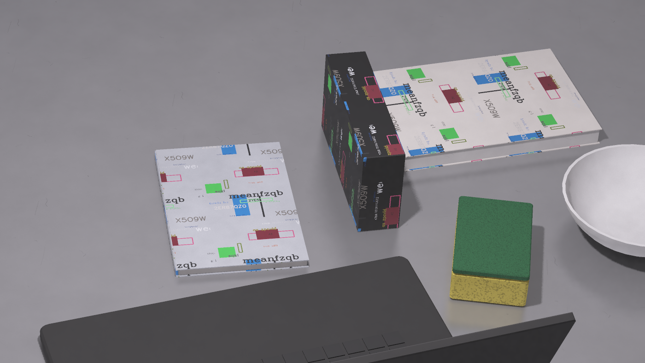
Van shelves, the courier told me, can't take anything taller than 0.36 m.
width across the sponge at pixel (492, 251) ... 0.07 m
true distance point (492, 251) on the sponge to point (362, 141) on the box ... 0.16 m
